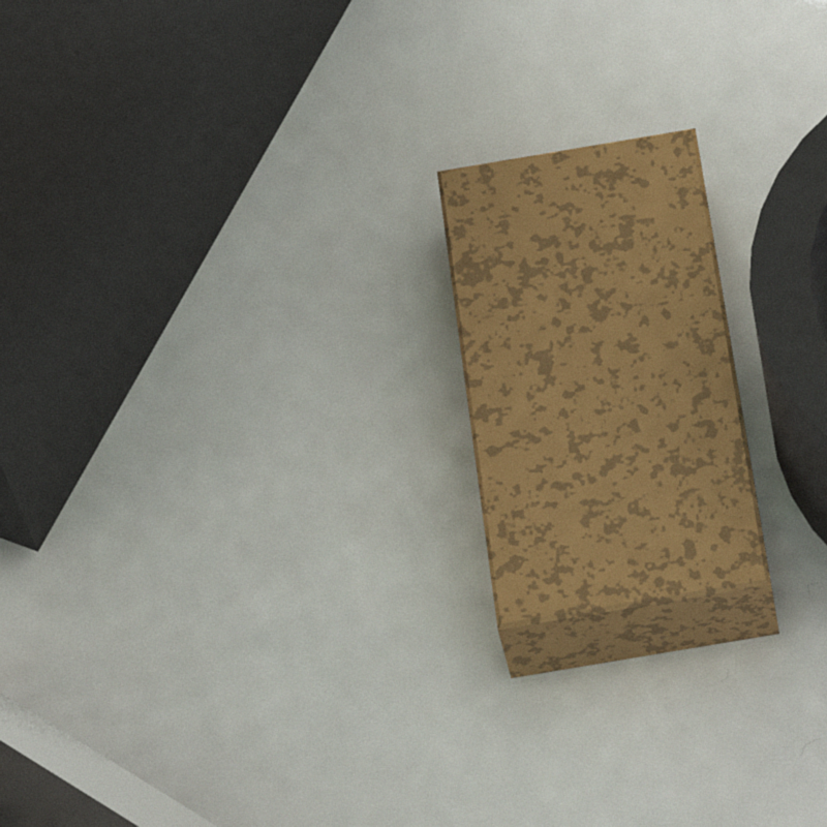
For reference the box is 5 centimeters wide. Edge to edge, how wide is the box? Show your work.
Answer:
Physical size ~ 5.0 cm (as stated)
So the width is 5.0 cm.
